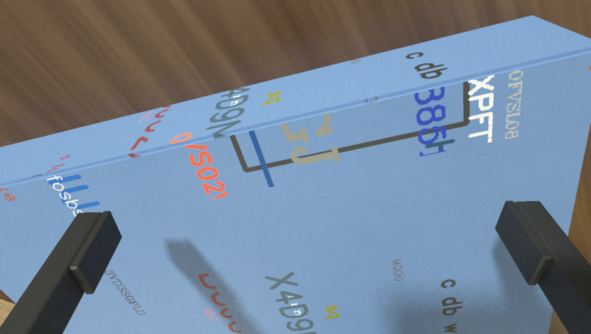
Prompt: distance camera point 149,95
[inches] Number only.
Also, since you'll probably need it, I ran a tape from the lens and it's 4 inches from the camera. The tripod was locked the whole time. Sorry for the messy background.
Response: 4

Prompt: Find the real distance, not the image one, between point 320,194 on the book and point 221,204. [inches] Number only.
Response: 0.9

